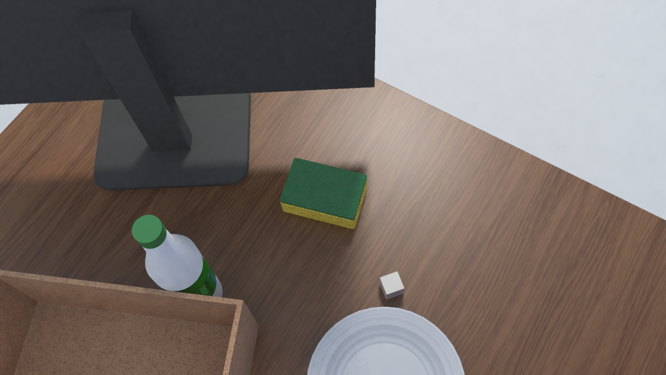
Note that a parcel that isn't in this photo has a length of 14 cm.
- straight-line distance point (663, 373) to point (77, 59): 79.5 cm.
